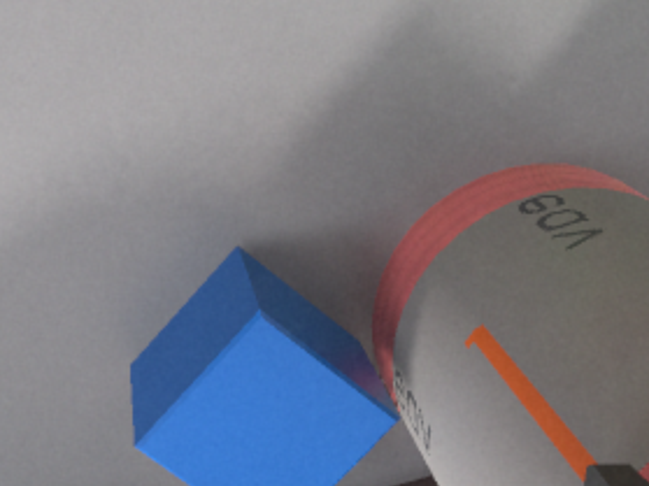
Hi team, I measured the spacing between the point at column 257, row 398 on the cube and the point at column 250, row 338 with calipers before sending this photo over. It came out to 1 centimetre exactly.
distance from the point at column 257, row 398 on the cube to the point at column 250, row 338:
1 centimetre
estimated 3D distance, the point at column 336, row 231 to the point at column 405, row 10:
3.9 centimetres
